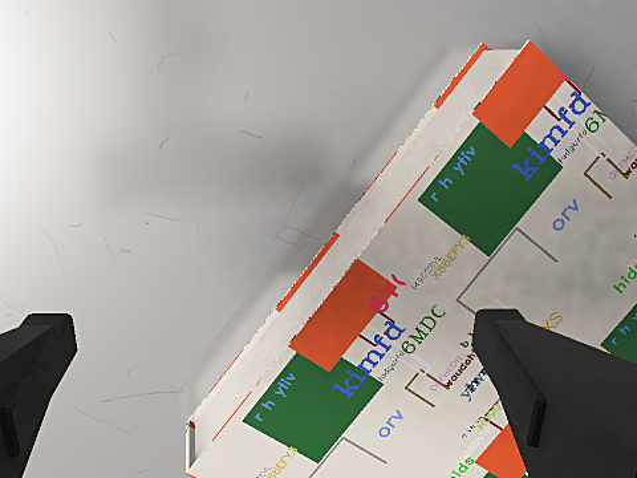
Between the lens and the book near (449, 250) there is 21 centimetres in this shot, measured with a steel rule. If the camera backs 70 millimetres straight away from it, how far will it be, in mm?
Going by the figure you gave, it's 280 millimetres.
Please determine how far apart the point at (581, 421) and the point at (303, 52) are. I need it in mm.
Straight line: 157 millimetres.
